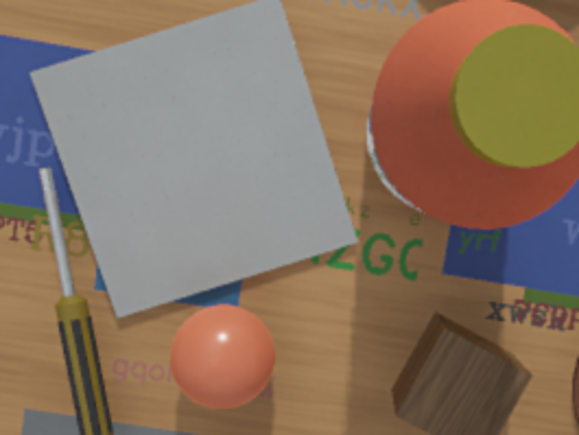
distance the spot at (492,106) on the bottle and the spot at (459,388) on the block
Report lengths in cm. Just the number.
17
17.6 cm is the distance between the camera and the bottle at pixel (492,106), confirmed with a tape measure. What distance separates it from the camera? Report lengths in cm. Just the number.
17.6
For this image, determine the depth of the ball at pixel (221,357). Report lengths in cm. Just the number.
32.9
